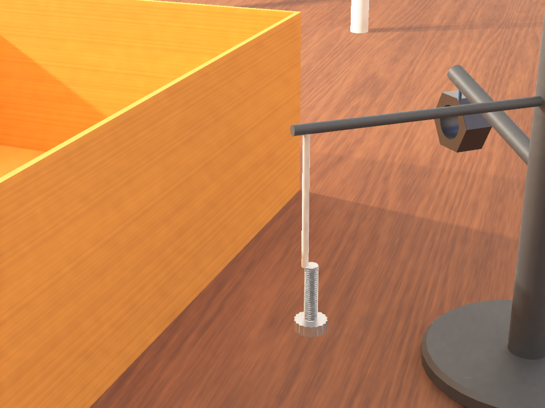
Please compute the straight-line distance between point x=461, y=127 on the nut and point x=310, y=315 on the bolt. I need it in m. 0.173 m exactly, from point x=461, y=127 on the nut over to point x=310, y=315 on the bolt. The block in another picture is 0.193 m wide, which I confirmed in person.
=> 0.173
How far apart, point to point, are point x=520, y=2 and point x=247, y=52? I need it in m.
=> 0.993
